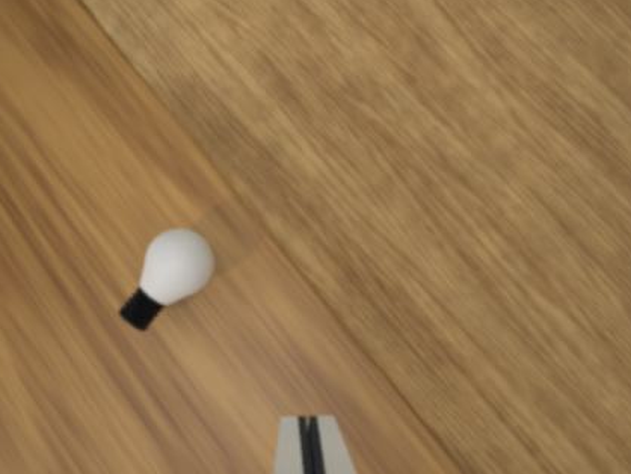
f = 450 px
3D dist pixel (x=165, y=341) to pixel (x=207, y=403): 3 cm
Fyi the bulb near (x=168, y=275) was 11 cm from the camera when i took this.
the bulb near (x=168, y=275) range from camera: 11 cm
